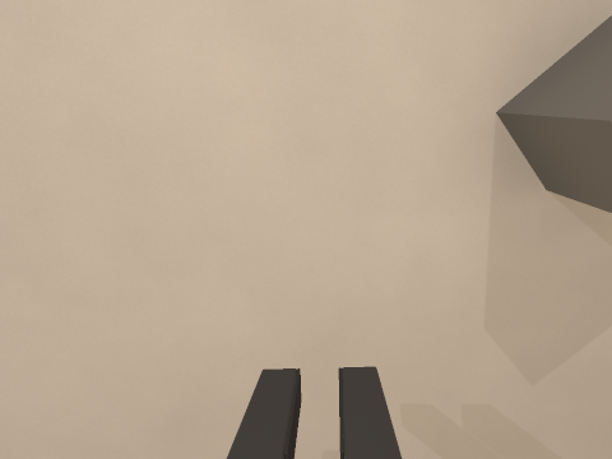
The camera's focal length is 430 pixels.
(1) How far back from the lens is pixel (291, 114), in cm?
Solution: 13.6 cm, roughly.
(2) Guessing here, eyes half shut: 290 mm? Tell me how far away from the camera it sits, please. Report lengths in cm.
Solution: The camera is 13.6 cm from pixel (291, 114).
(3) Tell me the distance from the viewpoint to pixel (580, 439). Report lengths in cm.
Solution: I'd estimate 18.5 cm.
